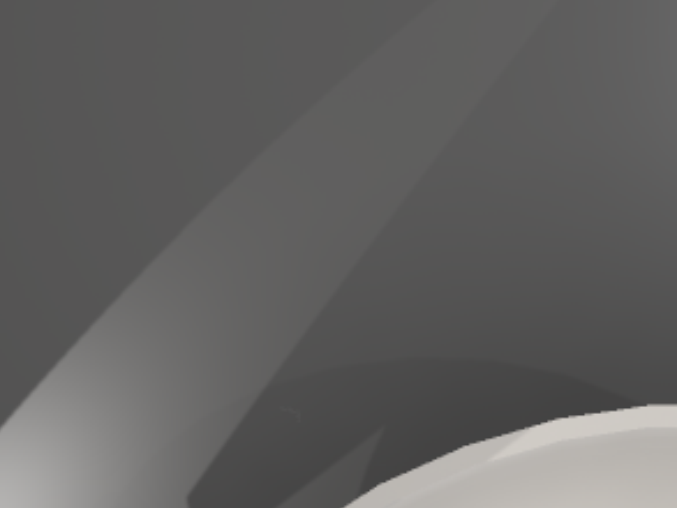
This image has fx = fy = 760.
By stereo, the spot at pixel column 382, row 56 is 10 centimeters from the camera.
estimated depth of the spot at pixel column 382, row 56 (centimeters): 10
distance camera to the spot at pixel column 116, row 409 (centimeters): 12
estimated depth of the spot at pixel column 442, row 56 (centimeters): 10
